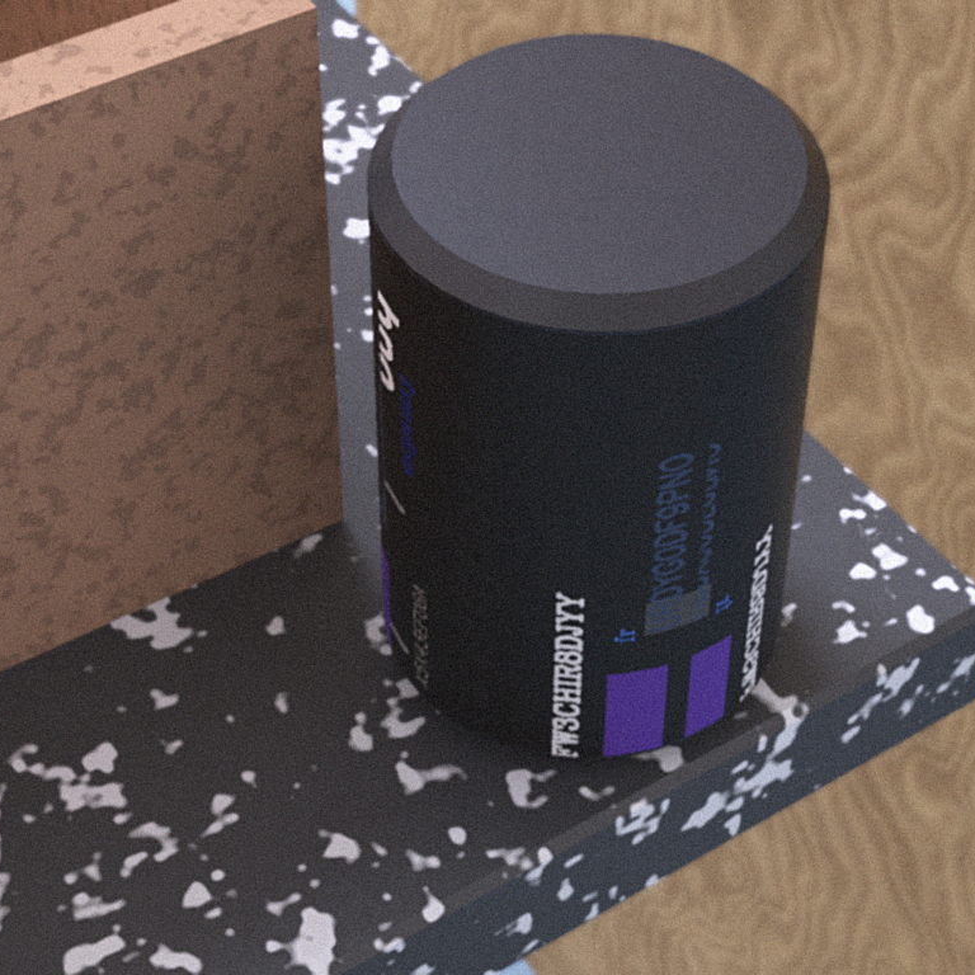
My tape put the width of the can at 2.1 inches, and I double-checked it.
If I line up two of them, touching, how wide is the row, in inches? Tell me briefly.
That would be 4.2 inches.
